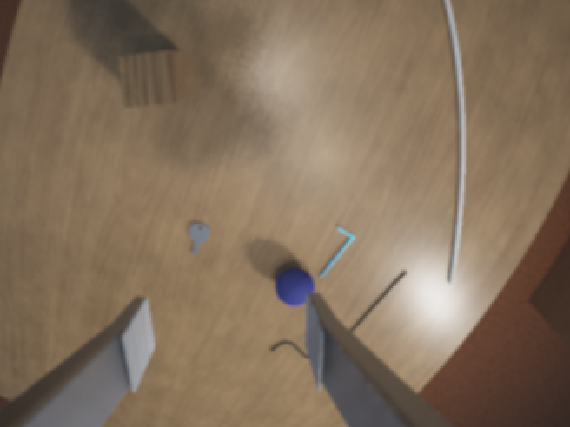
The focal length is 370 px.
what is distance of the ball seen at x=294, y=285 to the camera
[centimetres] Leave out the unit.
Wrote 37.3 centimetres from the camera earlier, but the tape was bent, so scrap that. 37.6
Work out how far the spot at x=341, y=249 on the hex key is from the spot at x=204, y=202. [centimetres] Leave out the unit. 15.7
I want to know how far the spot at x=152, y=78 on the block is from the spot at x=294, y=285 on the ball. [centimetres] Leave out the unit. 24
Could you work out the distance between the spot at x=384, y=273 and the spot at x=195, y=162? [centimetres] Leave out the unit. 25.1
